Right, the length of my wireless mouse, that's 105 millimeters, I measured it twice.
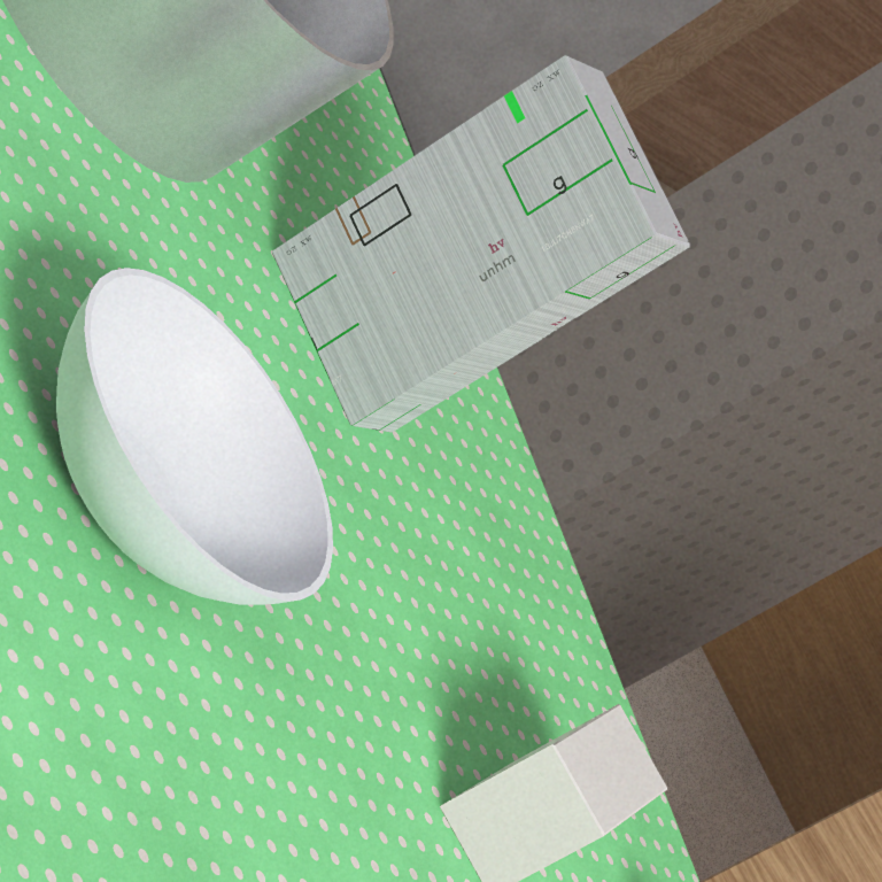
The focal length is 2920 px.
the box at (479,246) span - 167 millimeters
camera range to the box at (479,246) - 1253 millimeters
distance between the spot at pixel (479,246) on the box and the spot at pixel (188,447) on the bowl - 198 millimeters
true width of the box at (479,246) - 97 millimeters
